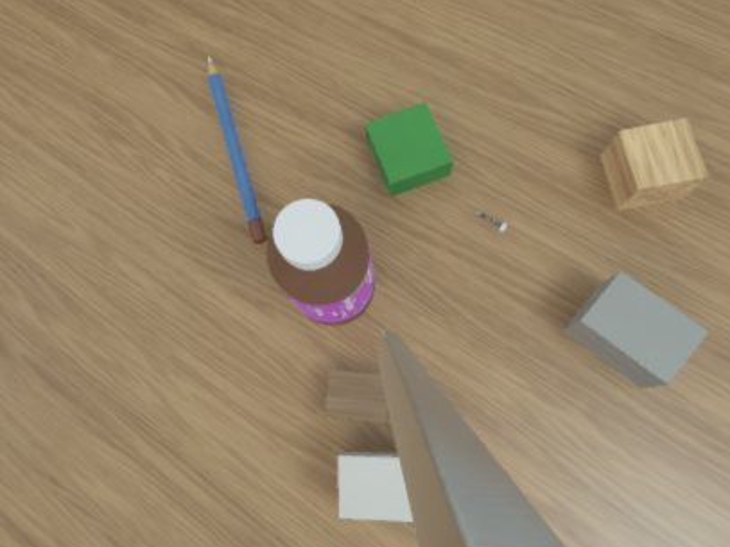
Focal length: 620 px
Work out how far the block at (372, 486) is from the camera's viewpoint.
32.5 cm

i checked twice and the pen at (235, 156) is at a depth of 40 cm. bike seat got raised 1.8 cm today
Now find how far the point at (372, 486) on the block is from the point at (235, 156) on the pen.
21.7 cm

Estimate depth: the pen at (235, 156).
40 cm

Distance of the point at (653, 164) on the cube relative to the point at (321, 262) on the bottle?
19.8 cm

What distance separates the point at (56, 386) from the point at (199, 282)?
11.3 cm

